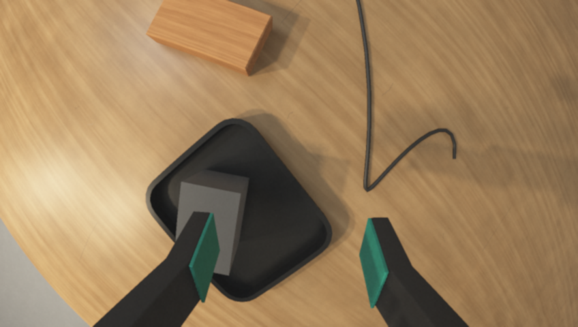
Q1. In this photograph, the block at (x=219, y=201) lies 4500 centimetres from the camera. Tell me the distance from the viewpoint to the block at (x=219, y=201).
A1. That 4500 centimetres doesn't fit this picture. I'd estimate 17.5 centimetres.

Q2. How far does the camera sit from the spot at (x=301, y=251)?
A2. 24.8 centimetres

